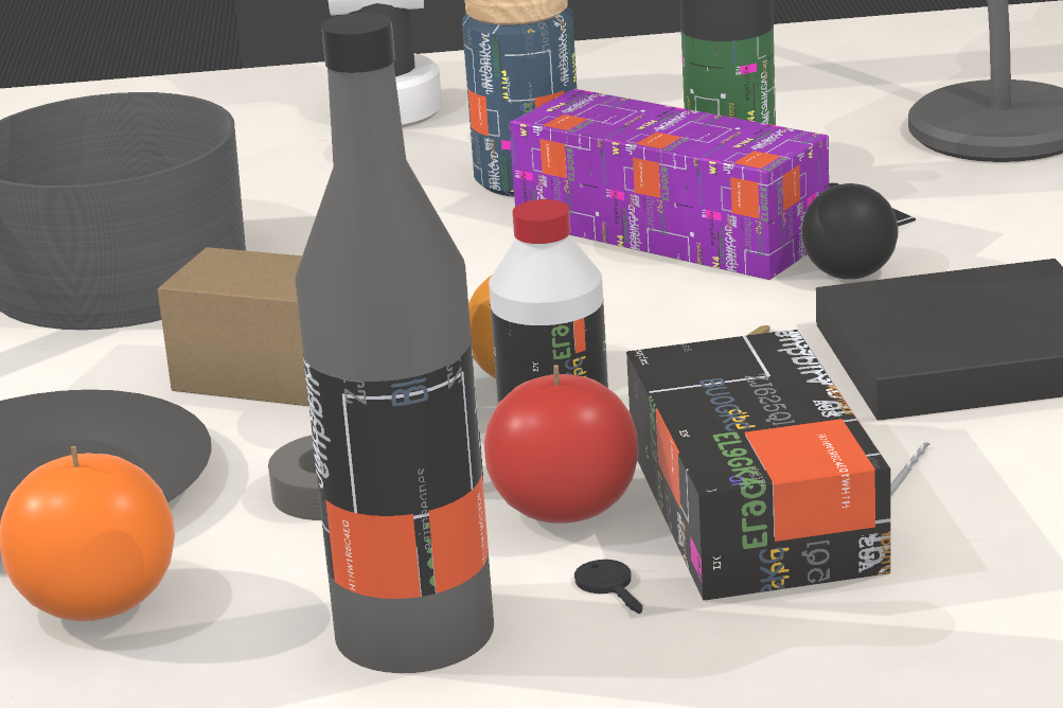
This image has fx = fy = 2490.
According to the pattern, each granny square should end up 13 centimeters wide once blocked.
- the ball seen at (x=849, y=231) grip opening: 6 centimeters.
